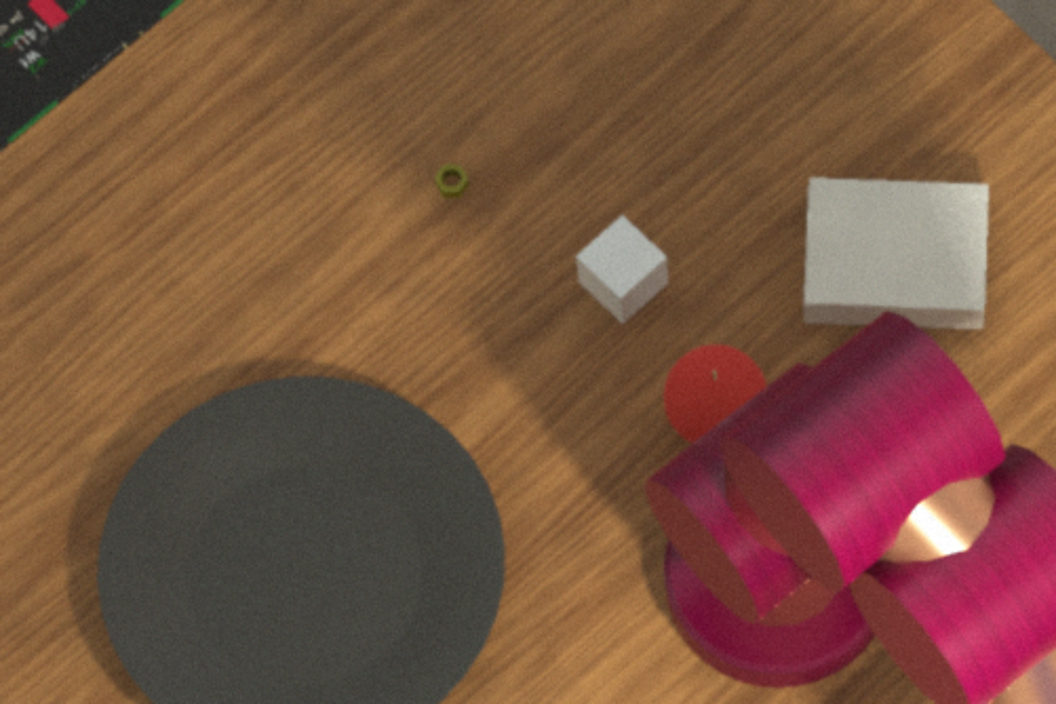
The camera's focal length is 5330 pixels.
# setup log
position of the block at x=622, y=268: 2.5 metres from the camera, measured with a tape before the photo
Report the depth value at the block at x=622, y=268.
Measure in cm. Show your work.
Depth ≈ 250.0 cm (from the question)
Answer: 250.0 cm
